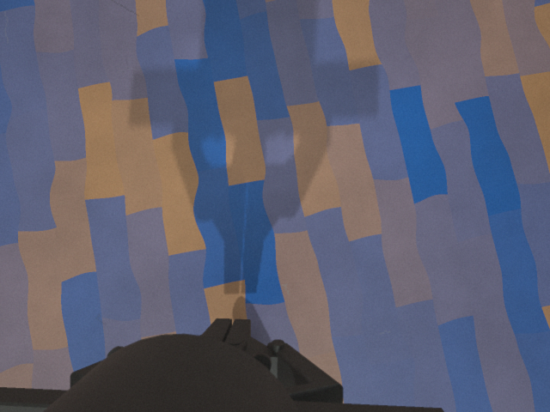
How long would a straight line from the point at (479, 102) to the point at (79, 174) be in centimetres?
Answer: About 21.1 cm.
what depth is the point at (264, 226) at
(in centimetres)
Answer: About 13.9 cm.
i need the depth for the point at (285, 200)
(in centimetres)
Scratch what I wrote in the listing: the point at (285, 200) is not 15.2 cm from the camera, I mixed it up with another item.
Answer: About 14 cm.
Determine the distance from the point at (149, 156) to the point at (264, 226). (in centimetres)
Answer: About 6.9 cm.
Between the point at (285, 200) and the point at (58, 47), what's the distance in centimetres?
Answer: About 14.6 cm.
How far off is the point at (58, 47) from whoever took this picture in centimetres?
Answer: About 14.7 cm.
